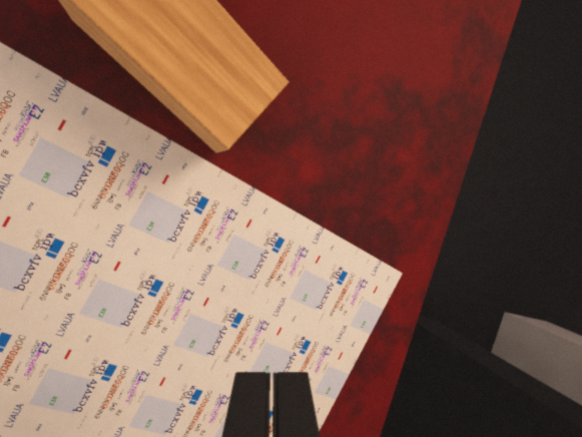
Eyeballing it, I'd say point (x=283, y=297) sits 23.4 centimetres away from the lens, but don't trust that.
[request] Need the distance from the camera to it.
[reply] about 20.5 centimetres
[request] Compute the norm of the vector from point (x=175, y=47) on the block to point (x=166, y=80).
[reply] about 1.3 centimetres
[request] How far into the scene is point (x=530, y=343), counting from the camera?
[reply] about 144.7 centimetres
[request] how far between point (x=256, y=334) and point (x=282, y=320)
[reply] about 1.9 centimetres
